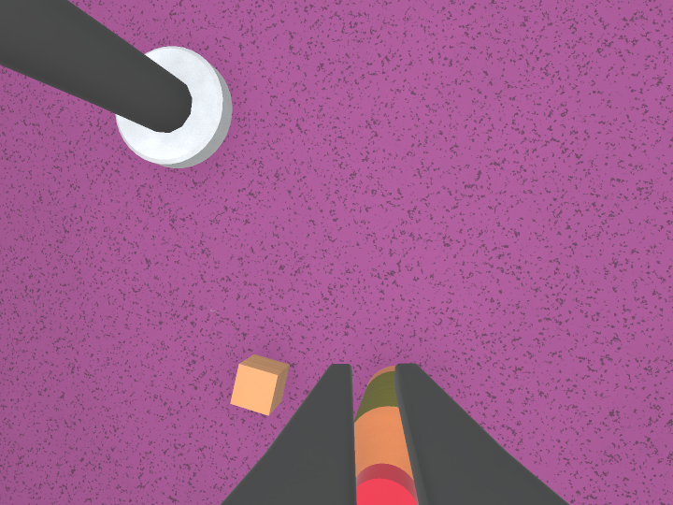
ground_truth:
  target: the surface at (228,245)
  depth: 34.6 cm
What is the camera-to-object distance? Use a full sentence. The scene depth at the surface at (228,245) is 34.6 cm.
